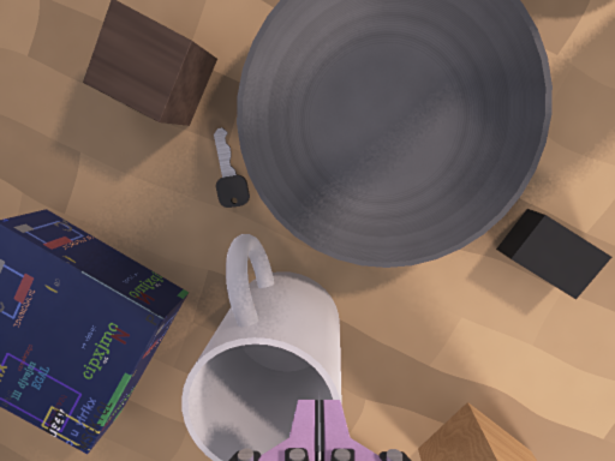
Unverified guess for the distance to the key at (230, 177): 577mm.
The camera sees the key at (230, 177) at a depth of 236mm.
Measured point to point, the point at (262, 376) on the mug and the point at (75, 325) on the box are 115mm apart.
